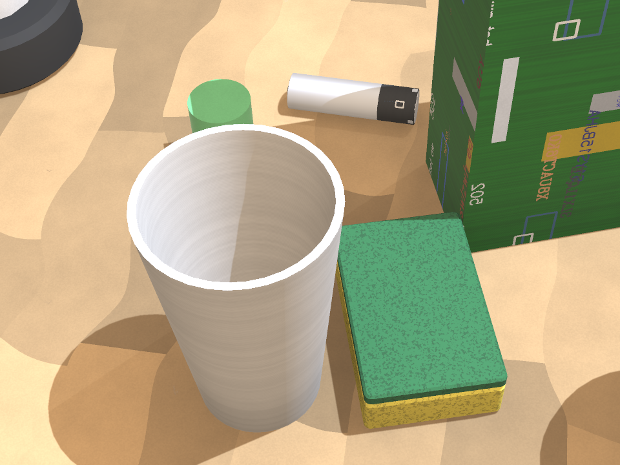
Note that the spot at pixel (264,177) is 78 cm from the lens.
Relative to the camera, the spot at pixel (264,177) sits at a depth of 78 cm.
